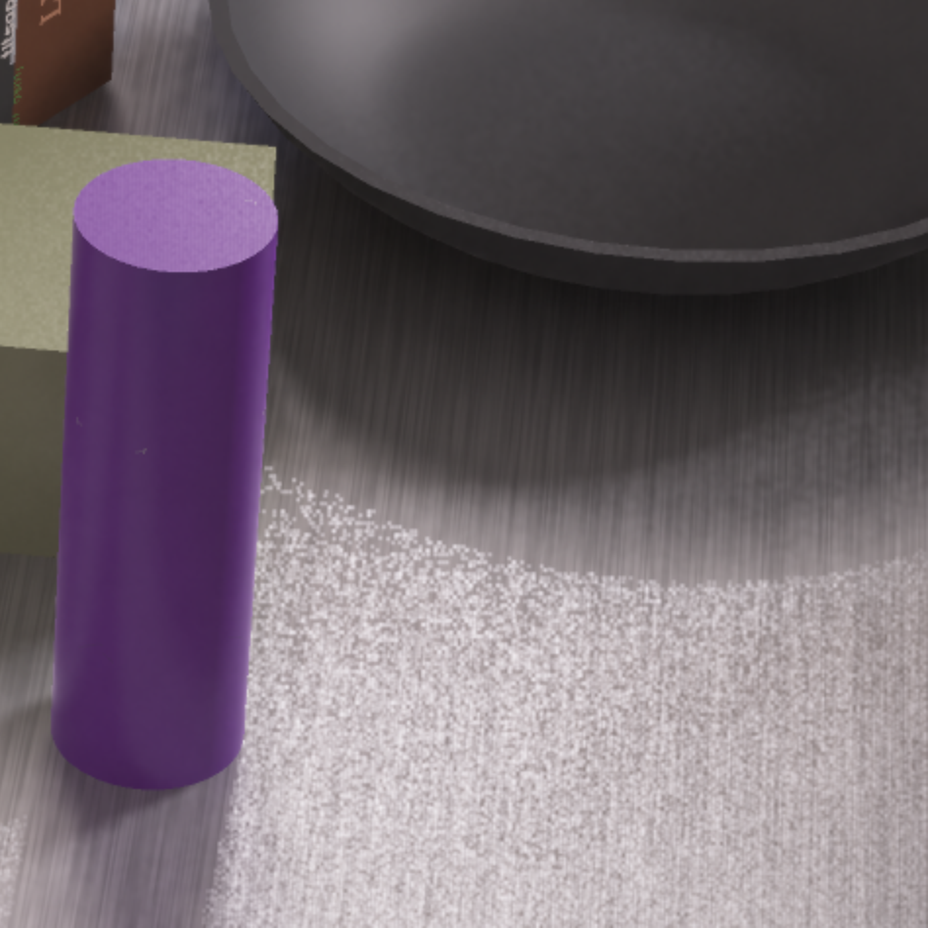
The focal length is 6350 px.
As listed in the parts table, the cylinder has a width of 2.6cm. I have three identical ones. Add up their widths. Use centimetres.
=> 7.8
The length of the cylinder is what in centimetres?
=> 8.9
